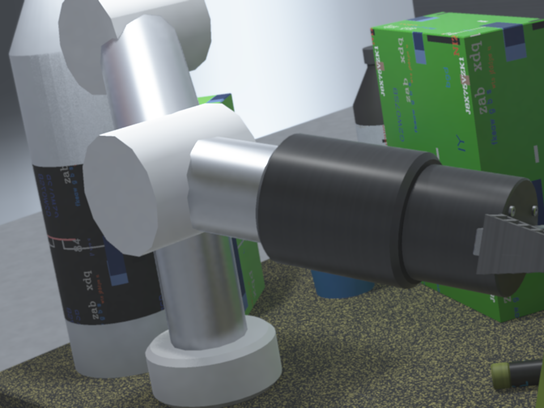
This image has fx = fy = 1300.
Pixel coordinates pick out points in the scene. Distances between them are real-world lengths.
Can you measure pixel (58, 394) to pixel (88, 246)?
10.6cm.
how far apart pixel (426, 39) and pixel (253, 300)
25.4cm.
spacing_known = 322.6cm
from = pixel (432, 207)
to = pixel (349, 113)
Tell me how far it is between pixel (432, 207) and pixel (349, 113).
322.6cm.
